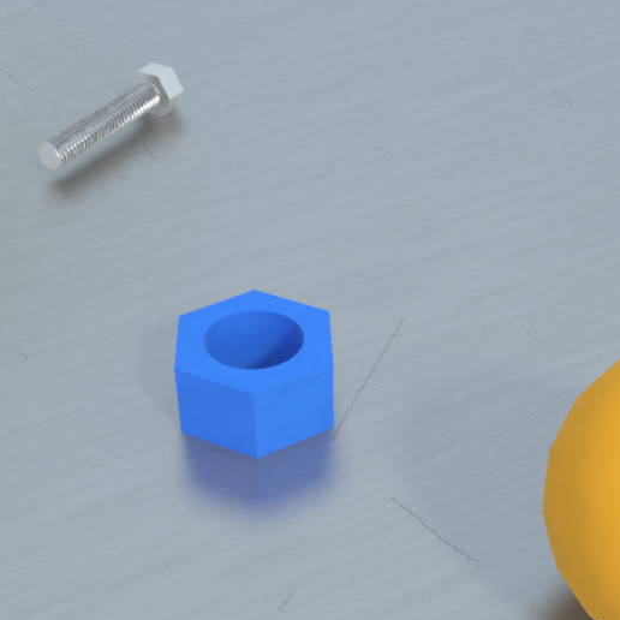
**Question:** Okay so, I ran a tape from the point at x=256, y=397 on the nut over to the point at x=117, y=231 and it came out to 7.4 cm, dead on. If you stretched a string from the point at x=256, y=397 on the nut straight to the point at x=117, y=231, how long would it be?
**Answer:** 7.4 cm.

